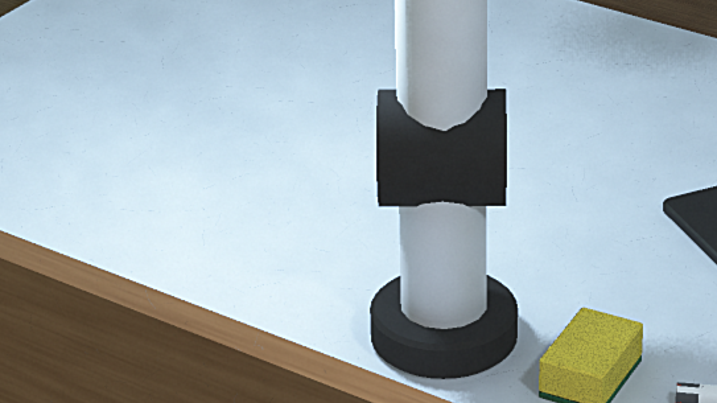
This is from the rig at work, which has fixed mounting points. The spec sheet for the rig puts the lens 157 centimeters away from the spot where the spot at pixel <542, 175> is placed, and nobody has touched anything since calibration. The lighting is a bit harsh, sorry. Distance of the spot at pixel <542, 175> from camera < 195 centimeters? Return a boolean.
true

